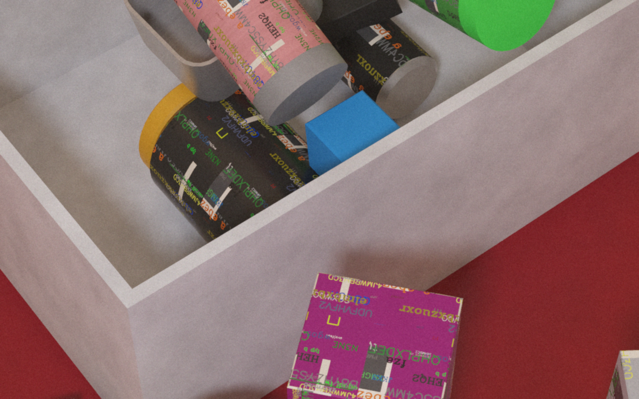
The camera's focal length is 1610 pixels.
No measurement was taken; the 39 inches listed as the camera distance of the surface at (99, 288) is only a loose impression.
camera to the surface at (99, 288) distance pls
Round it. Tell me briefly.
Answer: Close to 33 inches.
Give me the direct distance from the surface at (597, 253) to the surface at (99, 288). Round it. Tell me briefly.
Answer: That's roughly 14 inches.
